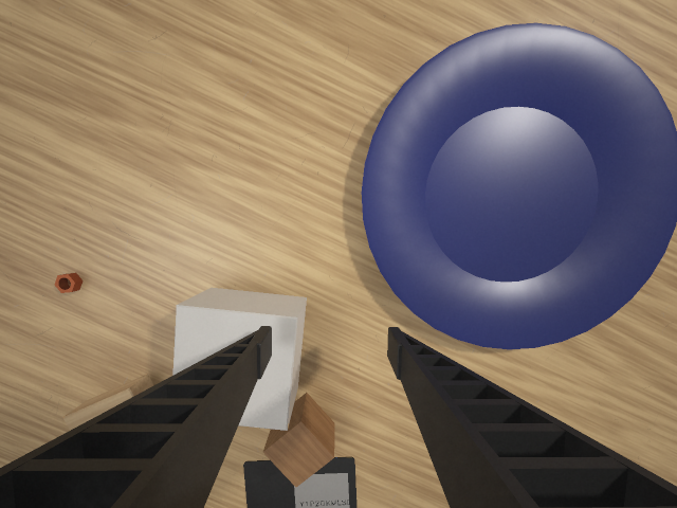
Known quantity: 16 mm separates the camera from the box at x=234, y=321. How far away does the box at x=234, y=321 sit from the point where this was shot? 16 mm can't be right. It looks like about 16.5 centimeters.
